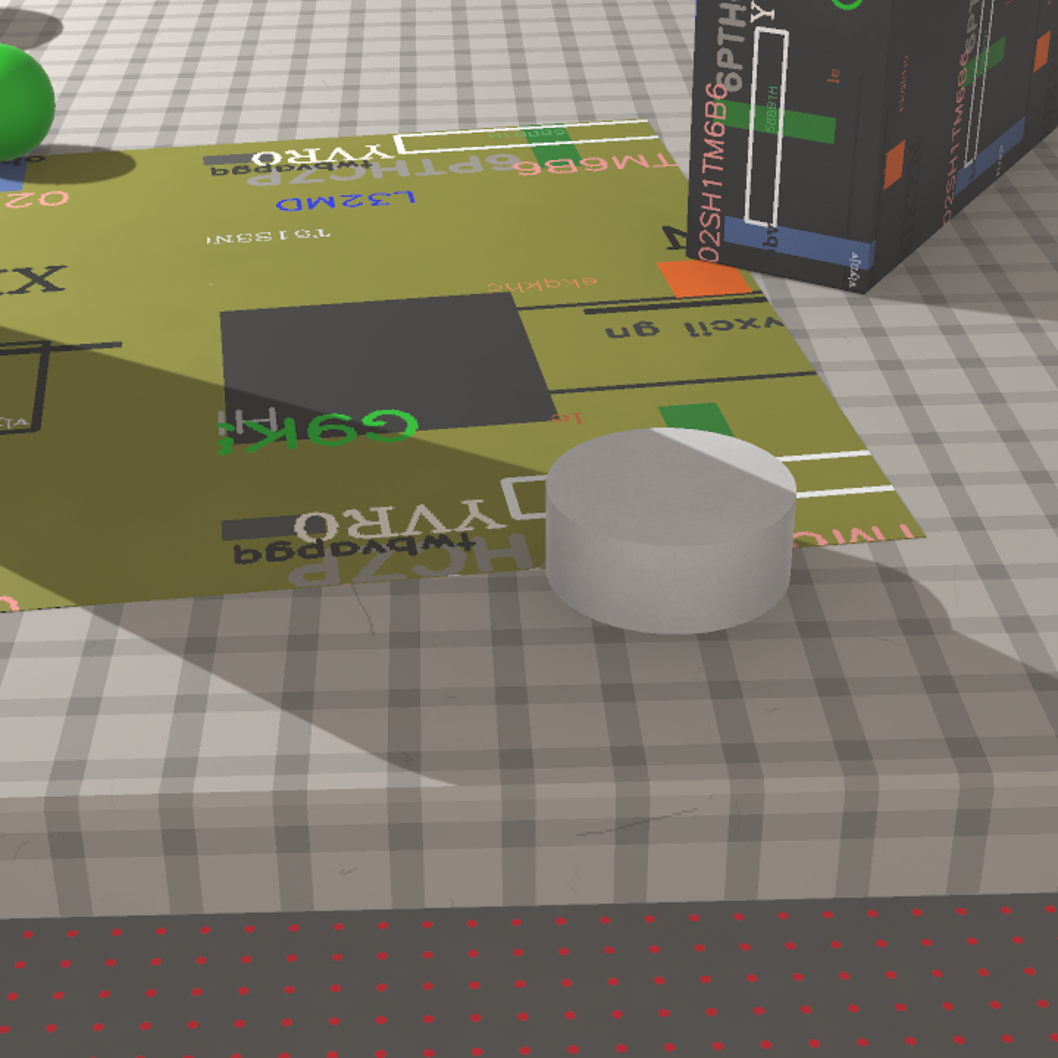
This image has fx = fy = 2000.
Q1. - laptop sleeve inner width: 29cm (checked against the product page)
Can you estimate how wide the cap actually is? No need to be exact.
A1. In reality, the cap is 5cm wide.

